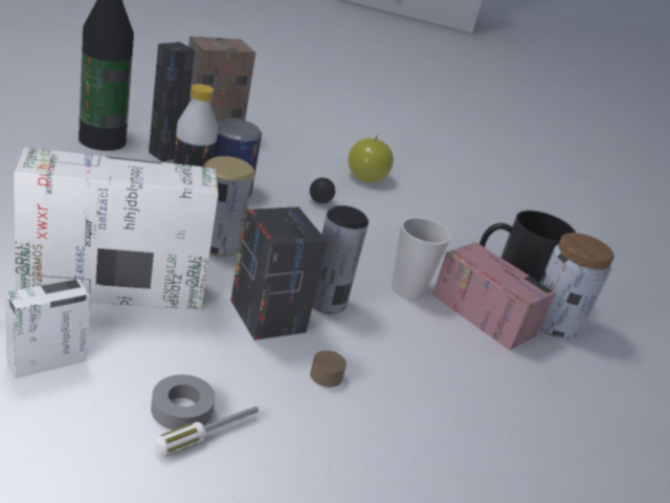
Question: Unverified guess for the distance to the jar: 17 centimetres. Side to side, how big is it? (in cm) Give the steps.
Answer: Distance ≈ 100.0 cm
Endpoints: (545, 273), (597, 298)
Size in pixels = √((597 − 545)² + (298 − 273)²) = 58 px
Focal length ≈ 750 px
Real size = distance × size in pixels / focal length = 100.0 × 58 / 750 = 7.7 cm
